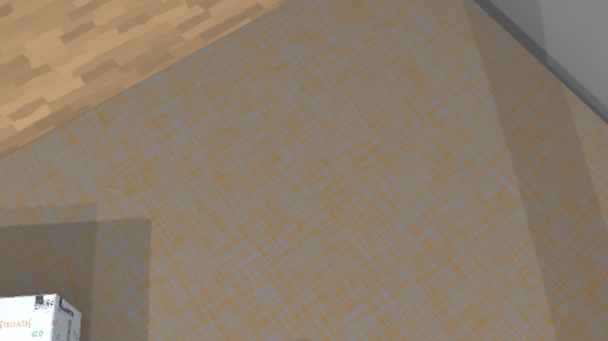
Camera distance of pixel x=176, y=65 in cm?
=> It's about 47.2 centimetres away.
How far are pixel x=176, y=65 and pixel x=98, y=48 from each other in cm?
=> Somewhere around 85.2 centimetres.
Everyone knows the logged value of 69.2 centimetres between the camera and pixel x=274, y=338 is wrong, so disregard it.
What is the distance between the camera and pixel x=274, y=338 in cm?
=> The depth is 38.7 centimetres.
